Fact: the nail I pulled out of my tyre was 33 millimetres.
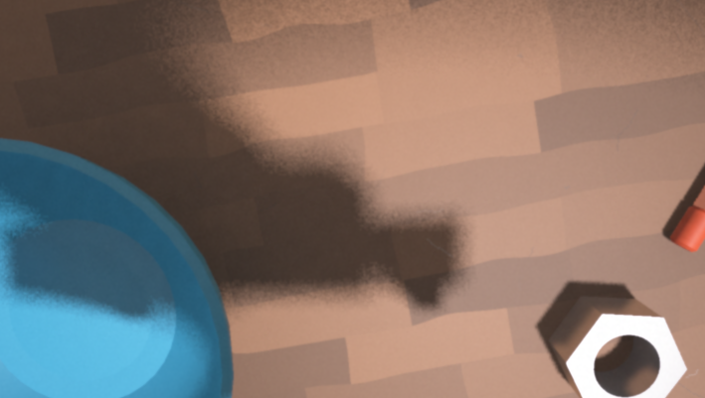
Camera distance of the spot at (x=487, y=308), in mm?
Approximately 182 millimetres.
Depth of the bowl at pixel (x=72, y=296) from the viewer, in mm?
That's 180 millimetres.
